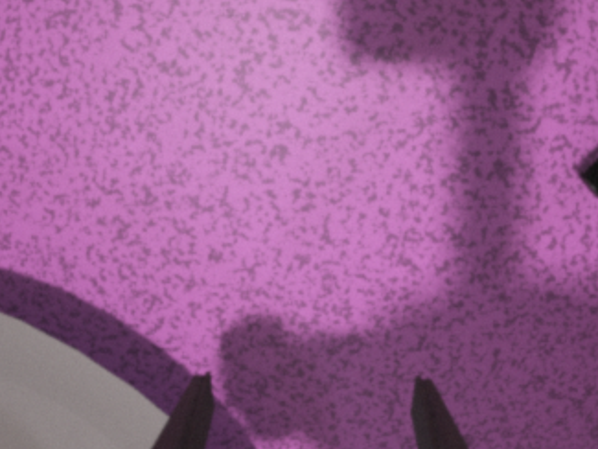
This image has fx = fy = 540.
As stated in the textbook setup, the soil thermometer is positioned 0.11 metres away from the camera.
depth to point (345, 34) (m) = 0.12
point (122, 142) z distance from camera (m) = 0.13
